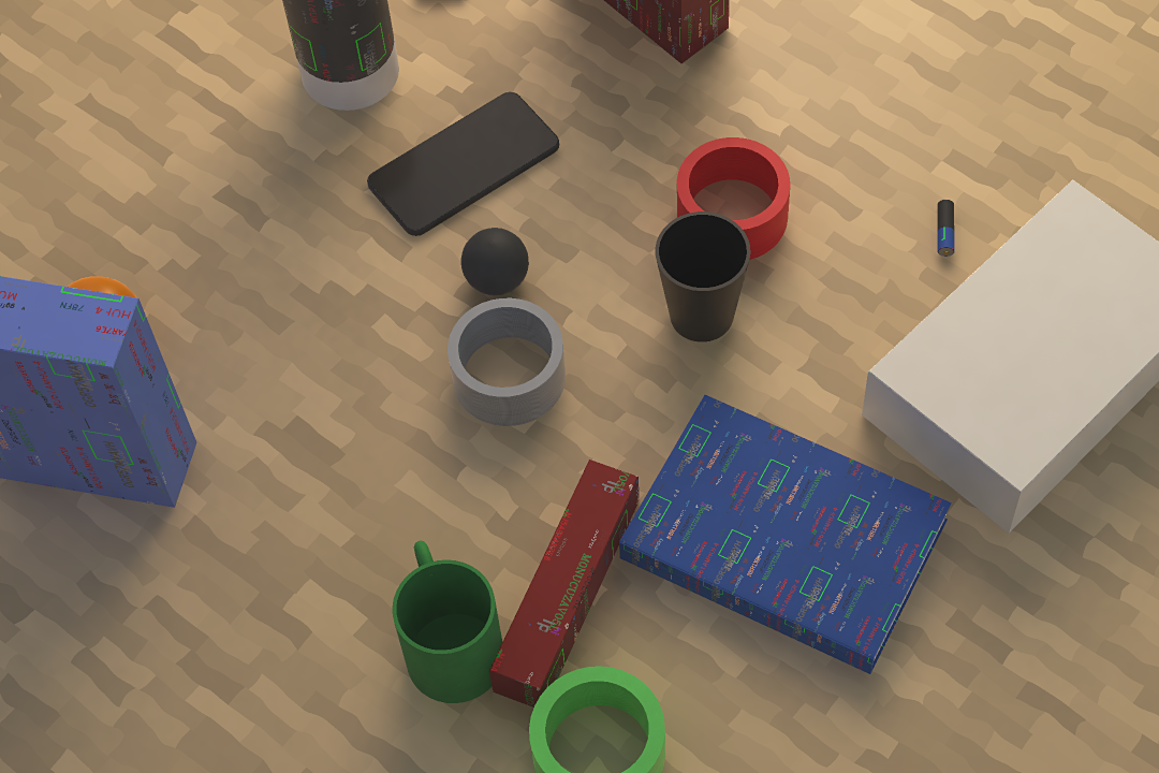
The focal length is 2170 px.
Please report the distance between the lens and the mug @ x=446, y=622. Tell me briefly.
Measured from the camera, the mug @ x=446, y=622 is 1.68 m away.
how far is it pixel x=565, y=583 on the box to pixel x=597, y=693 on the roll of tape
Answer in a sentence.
Taking depth into account, pixel x=565, y=583 on the box and pixel x=597, y=693 on the roll of tape are 0.09 m apart.
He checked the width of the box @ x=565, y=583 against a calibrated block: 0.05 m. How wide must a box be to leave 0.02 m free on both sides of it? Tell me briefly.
That comes to 0.09 m.
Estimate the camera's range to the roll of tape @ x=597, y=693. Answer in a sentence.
The roll of tape @ x=597, y=693 has a depth from the camera of 1.65 m.
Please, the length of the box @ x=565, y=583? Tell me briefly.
The longest visible dimension of the box @ x=565, y=583 is 0.2 m.
